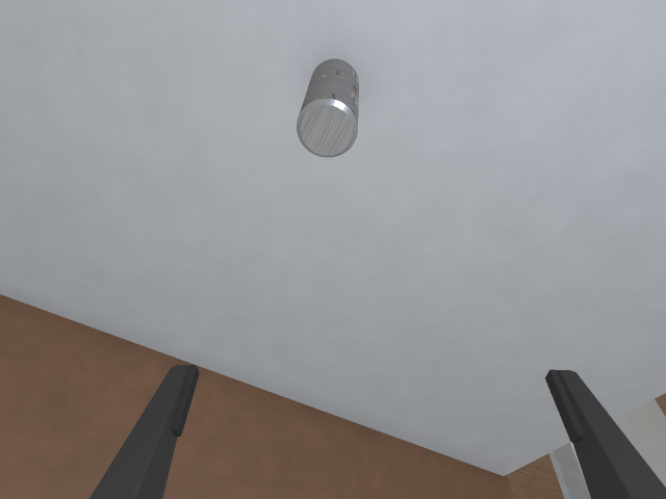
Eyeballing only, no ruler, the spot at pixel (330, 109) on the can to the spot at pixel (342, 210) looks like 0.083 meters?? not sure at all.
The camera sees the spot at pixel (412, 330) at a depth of 0.706 meters.
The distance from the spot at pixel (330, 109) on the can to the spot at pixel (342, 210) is 0.228 meters.
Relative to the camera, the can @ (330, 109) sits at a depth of 0.35 meters.
